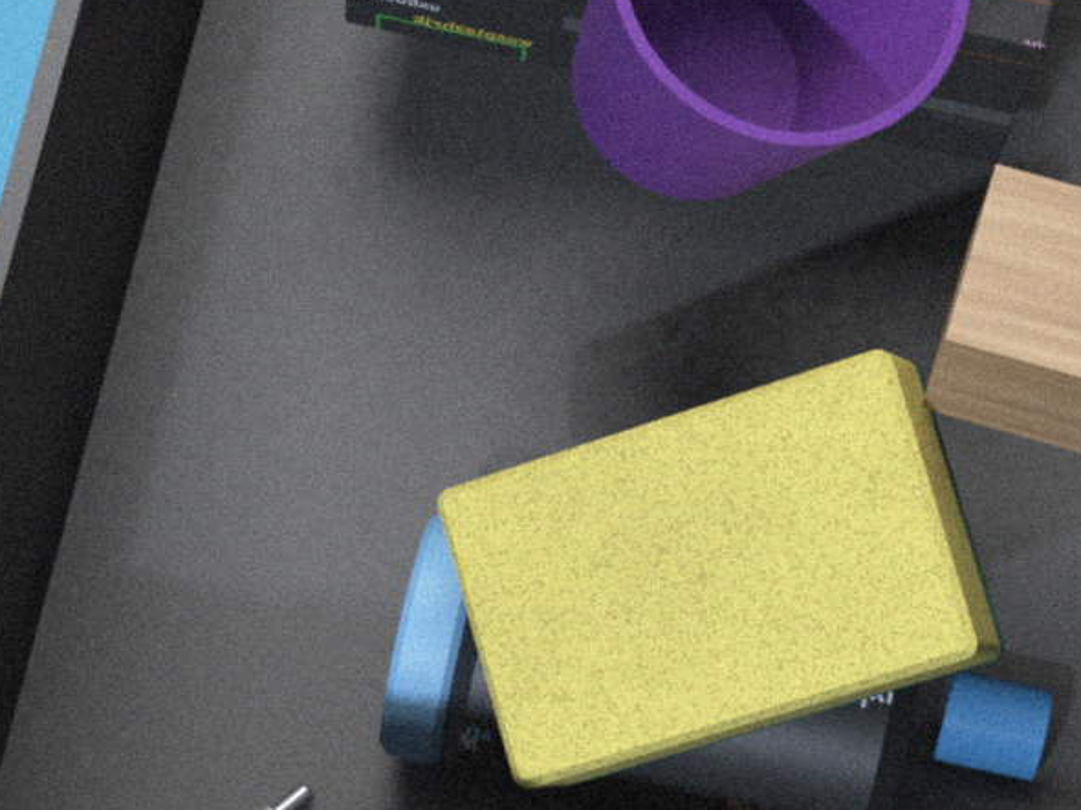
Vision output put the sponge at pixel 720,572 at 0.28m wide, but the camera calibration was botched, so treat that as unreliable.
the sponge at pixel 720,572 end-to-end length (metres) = 0.113
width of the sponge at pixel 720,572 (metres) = 0.073
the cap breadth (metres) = 0.026
